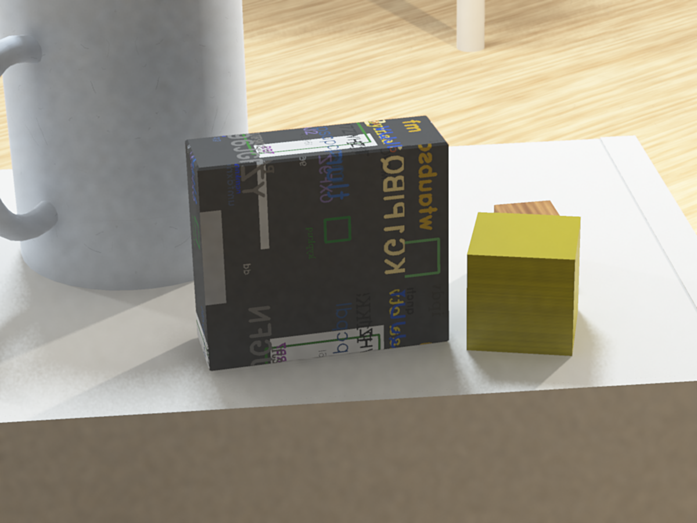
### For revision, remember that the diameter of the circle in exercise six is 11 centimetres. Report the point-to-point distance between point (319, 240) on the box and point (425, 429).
About 7.3 centimetres

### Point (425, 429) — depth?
About 63 centimetres

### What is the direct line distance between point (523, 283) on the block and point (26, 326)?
About 18.1 centimetres

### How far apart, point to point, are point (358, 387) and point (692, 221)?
About 91.7 centimetres

